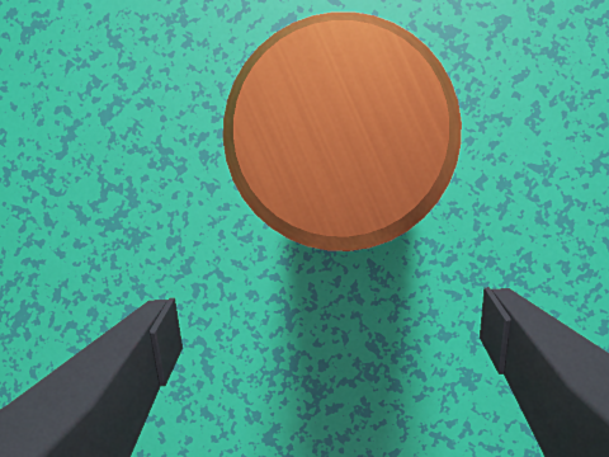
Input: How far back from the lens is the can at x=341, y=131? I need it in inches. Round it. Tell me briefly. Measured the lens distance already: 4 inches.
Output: That's given as 4 inches.
